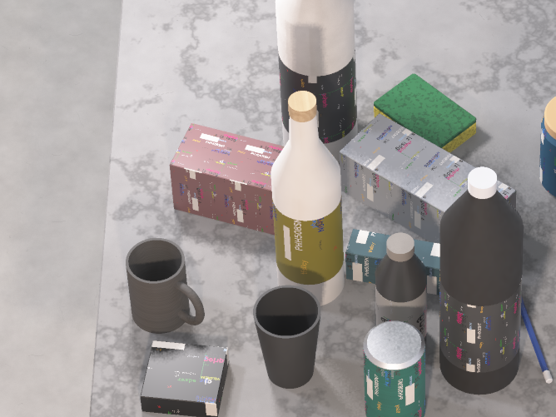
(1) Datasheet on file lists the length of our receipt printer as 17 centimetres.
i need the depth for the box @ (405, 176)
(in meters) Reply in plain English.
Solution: About 3.46 m from the camera.
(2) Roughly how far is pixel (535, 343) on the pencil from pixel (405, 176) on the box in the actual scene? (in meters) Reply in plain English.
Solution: 0.25 m
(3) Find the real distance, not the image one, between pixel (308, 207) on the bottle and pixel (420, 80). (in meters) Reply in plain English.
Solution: That's roughly 0.38 m.
